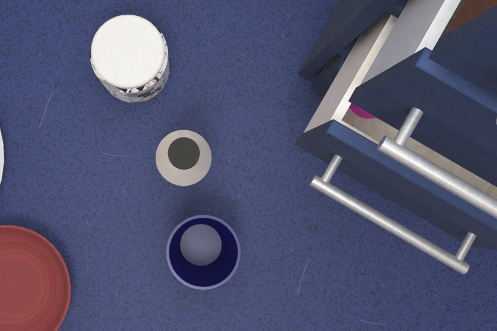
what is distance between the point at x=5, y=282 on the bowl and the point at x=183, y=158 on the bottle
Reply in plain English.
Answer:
35 centimeters
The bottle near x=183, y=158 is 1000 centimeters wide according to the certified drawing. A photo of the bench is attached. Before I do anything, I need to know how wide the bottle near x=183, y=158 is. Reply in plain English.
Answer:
That 1000 centimeters doesn't fit this picture. I'd estimate 5.8 centimeters.
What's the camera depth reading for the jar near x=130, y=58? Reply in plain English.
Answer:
Roughly 75.2 centimeters from the viewpoint.
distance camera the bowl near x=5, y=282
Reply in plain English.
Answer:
About 84.9 centimeters.
